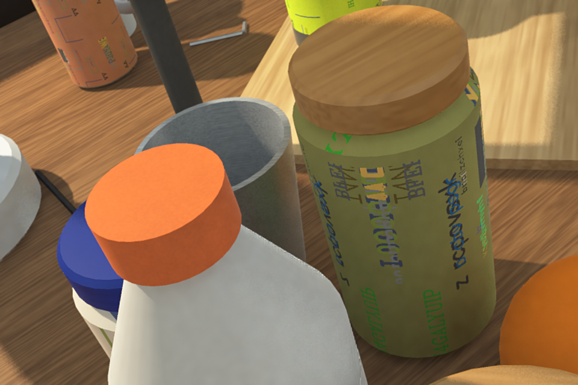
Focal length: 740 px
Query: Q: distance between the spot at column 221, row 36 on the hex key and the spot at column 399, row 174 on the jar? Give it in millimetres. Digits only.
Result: 355
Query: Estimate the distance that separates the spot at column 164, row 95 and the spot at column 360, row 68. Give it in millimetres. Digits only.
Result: 307
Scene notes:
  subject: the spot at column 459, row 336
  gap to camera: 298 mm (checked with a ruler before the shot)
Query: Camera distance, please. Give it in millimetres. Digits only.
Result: 298
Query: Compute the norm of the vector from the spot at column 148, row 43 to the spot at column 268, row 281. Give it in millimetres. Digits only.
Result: 258
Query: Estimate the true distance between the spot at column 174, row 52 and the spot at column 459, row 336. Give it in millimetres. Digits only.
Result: 209
